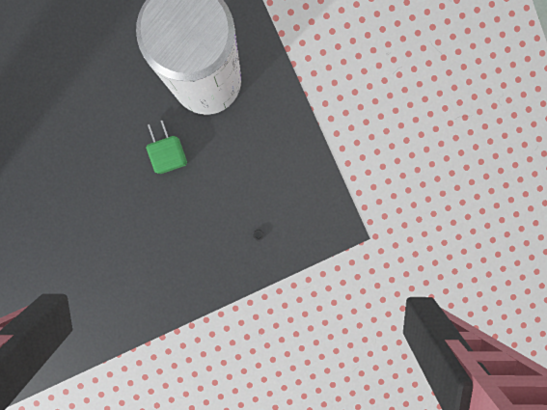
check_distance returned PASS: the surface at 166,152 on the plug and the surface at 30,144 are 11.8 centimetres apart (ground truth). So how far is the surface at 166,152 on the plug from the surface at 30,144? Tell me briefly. 11.8 centimetres, going by the figure you gave.
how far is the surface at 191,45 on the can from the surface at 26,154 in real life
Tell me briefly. It comes to 19.6 centimetres.
